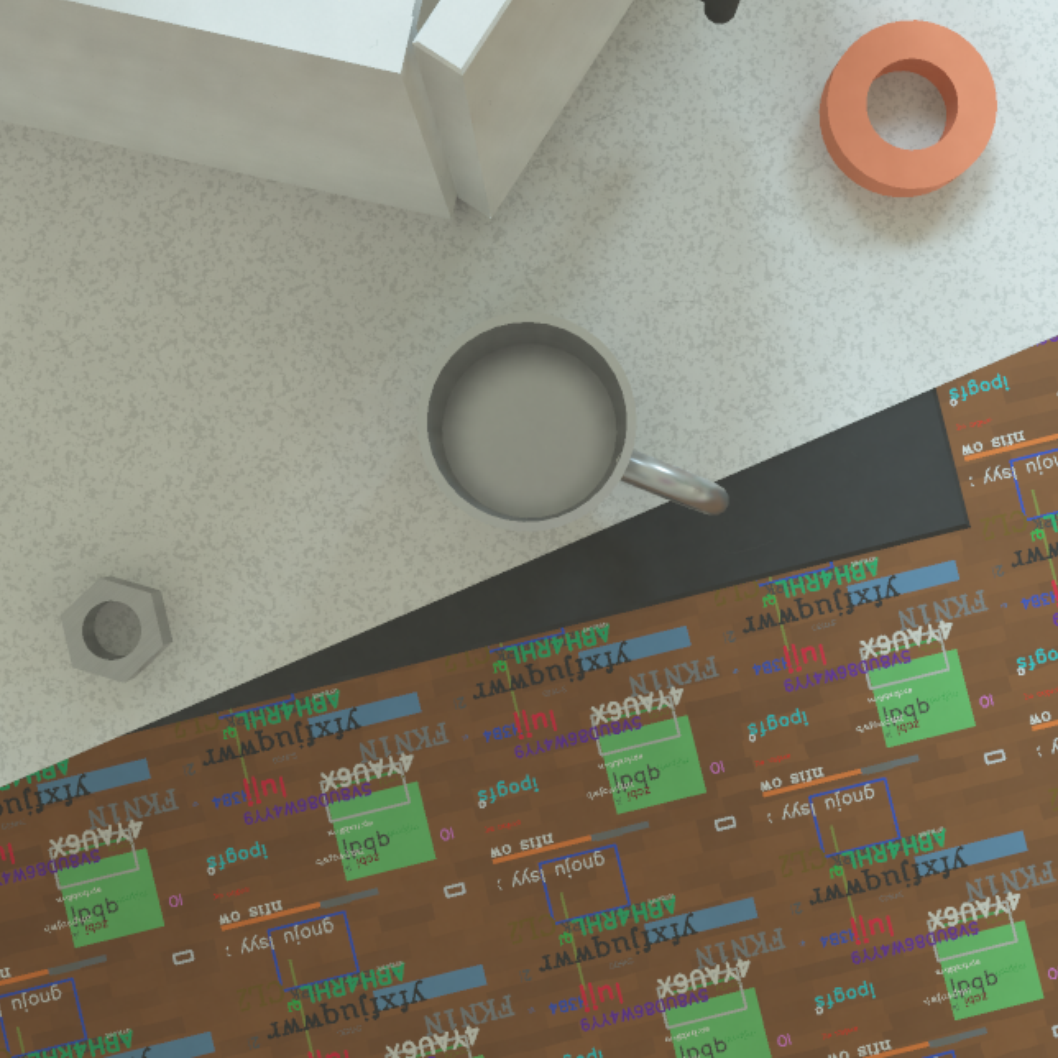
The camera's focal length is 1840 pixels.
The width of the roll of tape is 6.2 cm.
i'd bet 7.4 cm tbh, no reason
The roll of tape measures 6.2 cm across.
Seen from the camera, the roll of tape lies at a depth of 64 cm.
